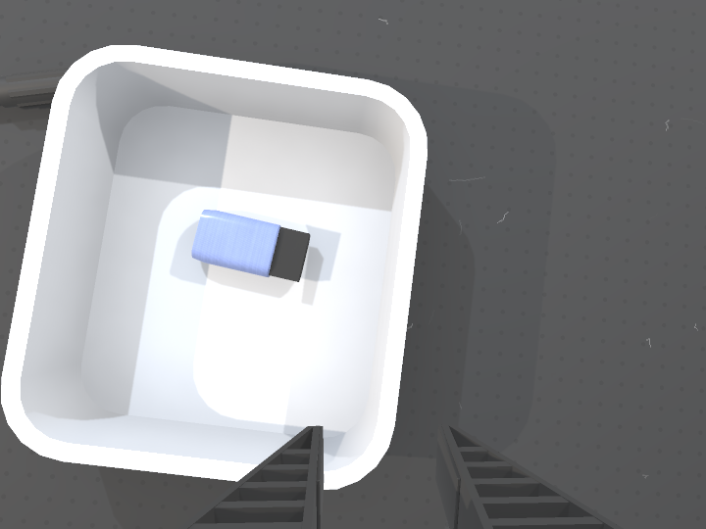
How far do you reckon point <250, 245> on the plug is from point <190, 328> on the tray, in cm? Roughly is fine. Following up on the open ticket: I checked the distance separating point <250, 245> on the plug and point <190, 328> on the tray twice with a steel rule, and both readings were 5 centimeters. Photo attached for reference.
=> 5
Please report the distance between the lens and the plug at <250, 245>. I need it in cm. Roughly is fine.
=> 21
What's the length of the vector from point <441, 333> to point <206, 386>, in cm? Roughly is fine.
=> 11
